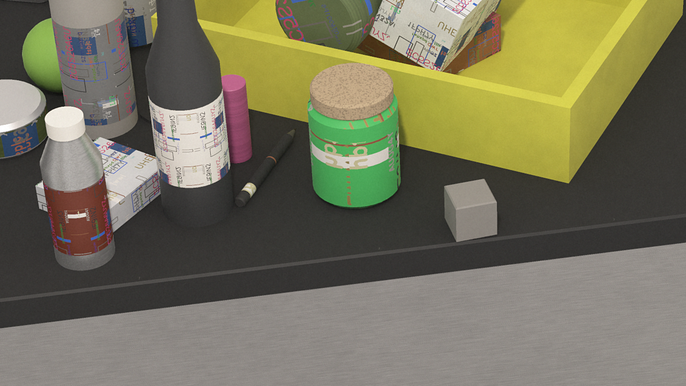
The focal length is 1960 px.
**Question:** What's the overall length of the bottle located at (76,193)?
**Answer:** 0.14 m.

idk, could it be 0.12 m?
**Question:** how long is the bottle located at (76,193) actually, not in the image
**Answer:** 0.14 m.

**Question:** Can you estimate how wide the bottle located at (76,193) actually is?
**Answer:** 0.05 m.

